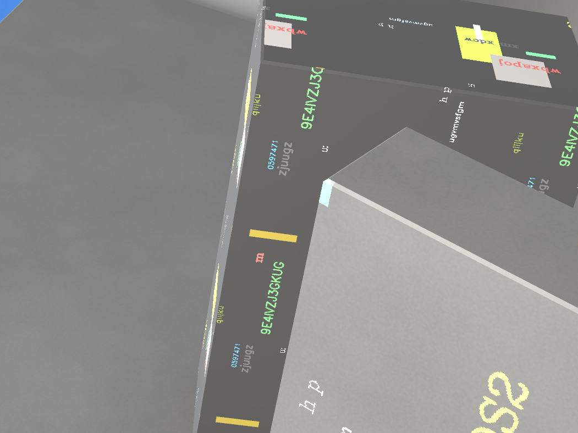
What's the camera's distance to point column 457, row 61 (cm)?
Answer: roughly 41.6 cm
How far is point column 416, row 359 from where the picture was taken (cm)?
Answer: roughly 32.2 cm
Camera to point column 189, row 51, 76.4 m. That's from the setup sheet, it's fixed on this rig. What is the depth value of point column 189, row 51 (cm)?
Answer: About 76.4 cm, going by the photo. Is 76.4 m a typo?
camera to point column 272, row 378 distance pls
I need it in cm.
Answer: roughly 46.2 cm
